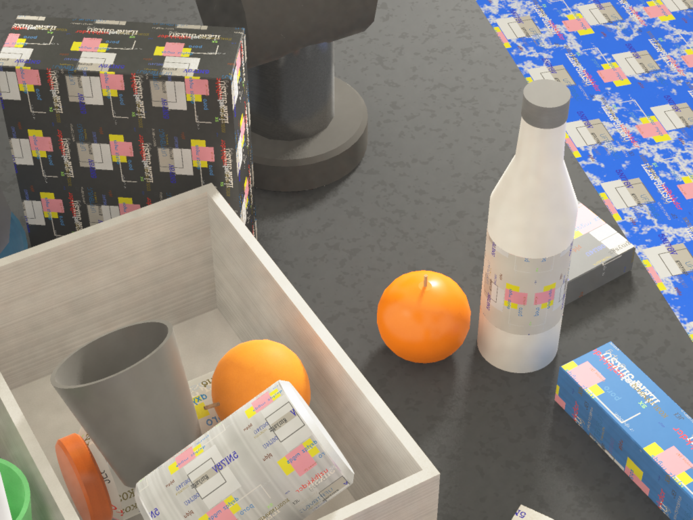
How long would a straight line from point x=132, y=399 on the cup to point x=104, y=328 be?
21.6 centimetres.
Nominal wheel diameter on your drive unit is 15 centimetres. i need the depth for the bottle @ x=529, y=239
95.1 centimetres.
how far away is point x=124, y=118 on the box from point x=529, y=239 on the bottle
29.3 centimetres.
